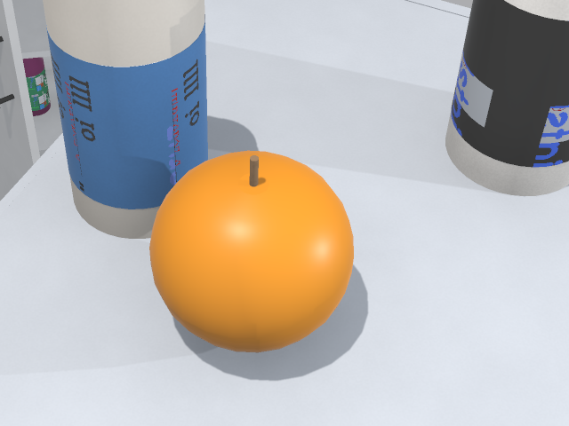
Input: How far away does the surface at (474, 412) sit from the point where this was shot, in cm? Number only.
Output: 31.7
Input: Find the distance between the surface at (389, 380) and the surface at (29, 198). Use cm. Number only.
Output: 14.7
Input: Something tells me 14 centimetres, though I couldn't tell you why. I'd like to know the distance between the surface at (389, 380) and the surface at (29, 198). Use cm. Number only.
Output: 14.7
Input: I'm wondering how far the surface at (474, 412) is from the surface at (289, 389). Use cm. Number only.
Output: 5.7
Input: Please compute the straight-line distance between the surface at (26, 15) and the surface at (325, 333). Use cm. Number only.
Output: 186.8
